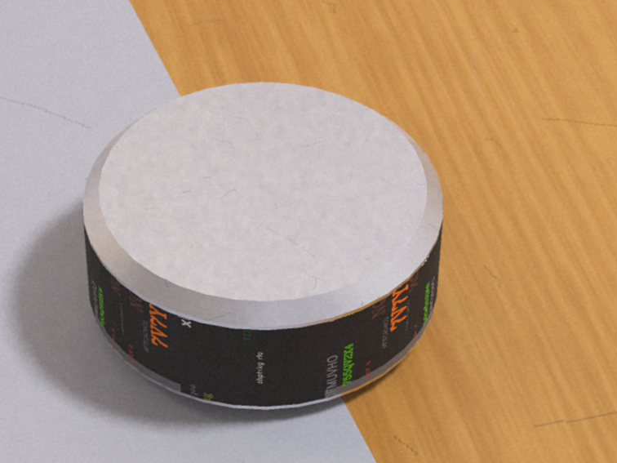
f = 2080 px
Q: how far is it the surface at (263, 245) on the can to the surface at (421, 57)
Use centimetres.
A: 12.7 centimetres
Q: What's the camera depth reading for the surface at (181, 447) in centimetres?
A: 47.6 centimetres
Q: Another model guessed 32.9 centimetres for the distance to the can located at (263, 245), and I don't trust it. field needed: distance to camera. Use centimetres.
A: 47.4 centimetres
